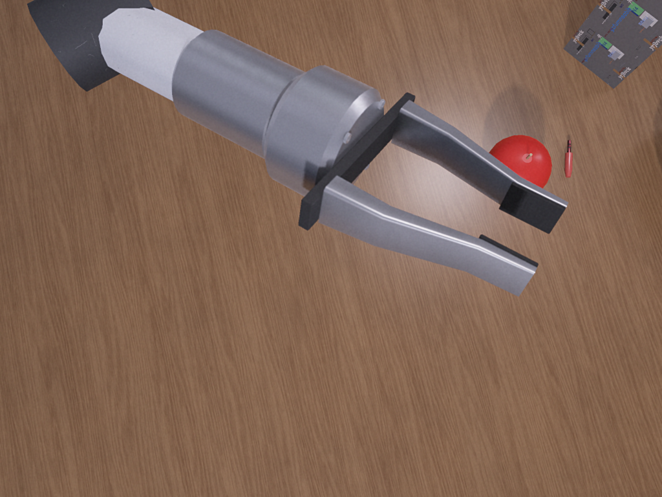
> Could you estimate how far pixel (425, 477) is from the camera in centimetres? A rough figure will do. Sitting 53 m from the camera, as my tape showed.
I think there's been a mix-up: it looks like 53 centimetres, not 53 m.
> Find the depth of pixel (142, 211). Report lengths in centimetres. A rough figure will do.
57 centimetres.
